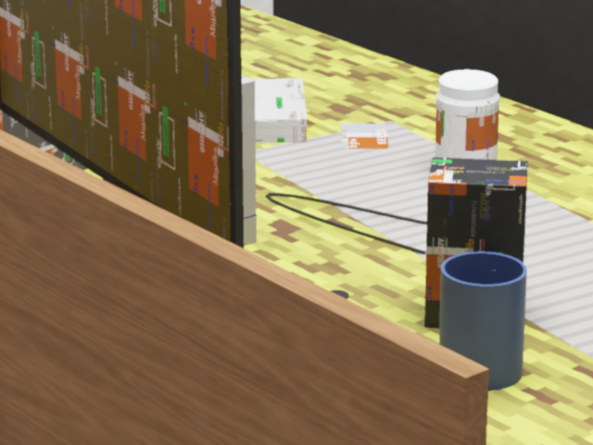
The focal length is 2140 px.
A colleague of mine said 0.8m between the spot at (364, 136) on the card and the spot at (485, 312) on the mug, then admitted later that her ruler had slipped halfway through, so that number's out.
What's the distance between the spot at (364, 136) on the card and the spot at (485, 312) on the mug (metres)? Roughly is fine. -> 0.7
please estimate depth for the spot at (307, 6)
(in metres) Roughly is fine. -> 3.1
